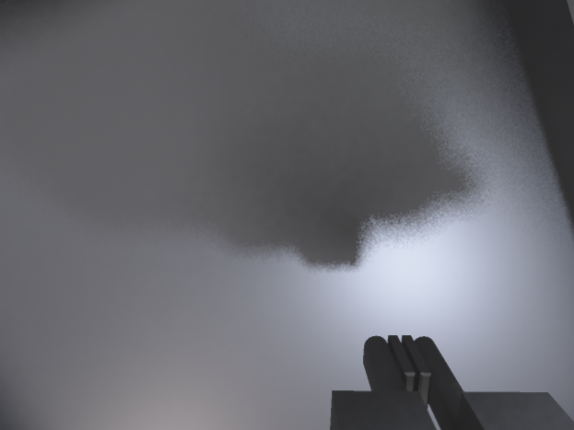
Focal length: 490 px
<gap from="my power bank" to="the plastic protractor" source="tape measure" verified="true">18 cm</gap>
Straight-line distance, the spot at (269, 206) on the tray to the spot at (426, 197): 5 cm.
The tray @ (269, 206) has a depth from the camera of 15 cm.
